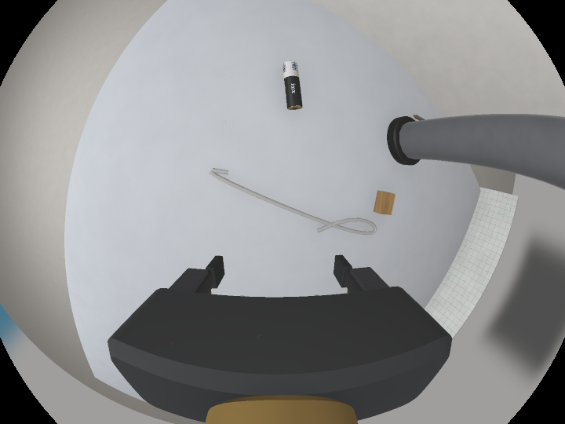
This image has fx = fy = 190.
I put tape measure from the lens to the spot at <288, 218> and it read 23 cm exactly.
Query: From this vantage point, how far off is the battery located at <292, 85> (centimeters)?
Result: 17.7 cm.
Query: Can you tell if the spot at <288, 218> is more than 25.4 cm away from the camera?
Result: No.
